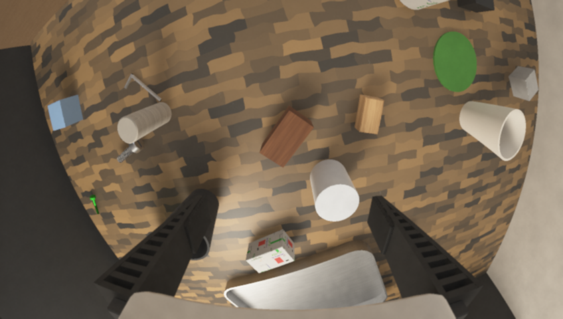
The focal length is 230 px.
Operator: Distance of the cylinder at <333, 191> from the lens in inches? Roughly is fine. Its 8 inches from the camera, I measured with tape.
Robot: 8 inches
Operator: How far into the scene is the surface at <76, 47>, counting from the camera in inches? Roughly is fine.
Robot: 8 inches
